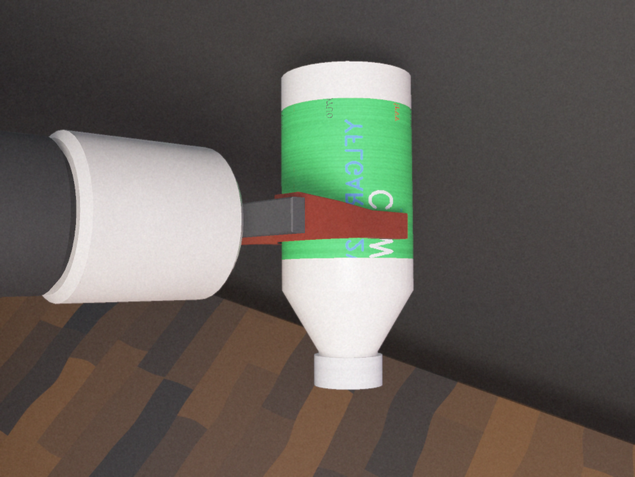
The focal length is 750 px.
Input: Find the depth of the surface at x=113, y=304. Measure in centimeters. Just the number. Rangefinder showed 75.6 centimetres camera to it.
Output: 75.6
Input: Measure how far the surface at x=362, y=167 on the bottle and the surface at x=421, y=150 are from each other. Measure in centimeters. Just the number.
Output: 14.4
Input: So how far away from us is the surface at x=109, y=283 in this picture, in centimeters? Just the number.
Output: 29.9
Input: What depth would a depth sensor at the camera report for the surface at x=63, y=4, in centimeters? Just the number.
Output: 60.3
